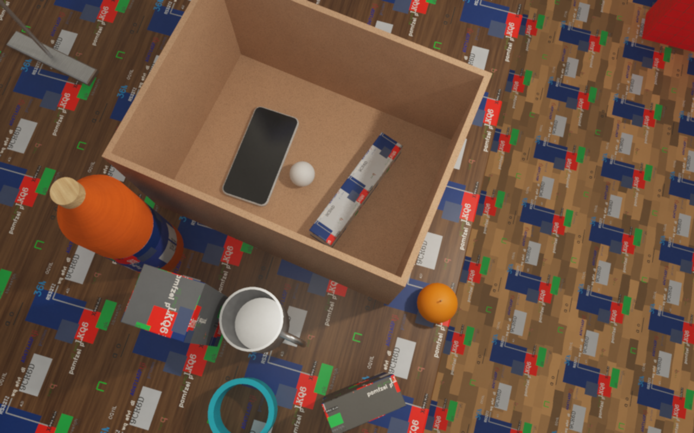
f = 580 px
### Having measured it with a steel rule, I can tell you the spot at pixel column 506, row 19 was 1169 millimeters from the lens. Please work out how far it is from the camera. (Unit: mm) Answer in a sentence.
The scene depth at the spot at pixel column 506, row 19 is 1169 millimeters.

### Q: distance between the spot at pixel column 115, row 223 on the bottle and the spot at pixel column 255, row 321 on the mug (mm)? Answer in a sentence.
The distance from the spot at pixel column 115, row 223 on the bottle to the spot at pixel column 255, row 321 on the mug is 336 millimeters.

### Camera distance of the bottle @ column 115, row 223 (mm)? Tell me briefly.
The depth of the bottle @ column 115, row 223 is 759 millimeters.

